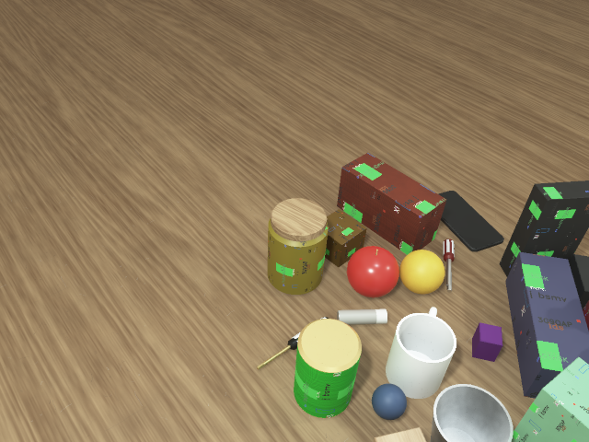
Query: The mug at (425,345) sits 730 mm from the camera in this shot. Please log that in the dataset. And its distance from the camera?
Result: 730 mm
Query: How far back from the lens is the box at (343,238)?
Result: around 838 mm
